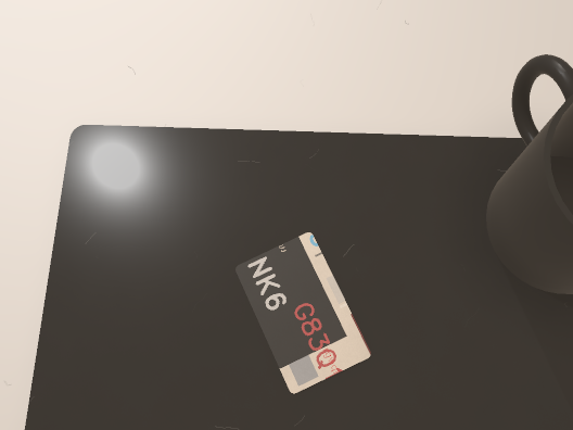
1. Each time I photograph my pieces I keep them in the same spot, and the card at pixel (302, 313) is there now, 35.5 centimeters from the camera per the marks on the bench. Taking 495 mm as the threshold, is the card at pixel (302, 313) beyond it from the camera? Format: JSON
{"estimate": false}
